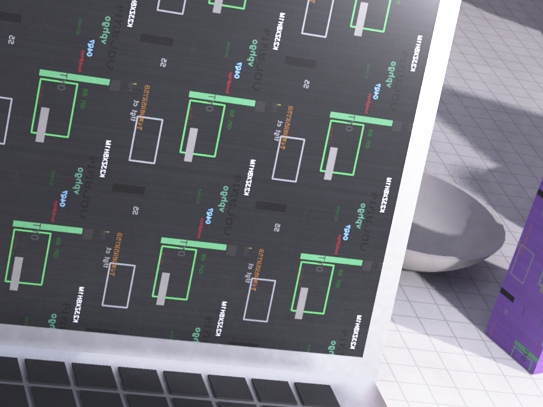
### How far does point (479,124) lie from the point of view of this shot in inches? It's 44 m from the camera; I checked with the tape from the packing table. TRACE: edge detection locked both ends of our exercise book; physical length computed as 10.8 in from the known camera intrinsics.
About 44 in, going by the photo. Is 44 m a typo?

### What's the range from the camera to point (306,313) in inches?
30.5 in

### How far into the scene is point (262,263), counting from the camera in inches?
30 in

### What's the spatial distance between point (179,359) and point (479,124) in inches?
16 in

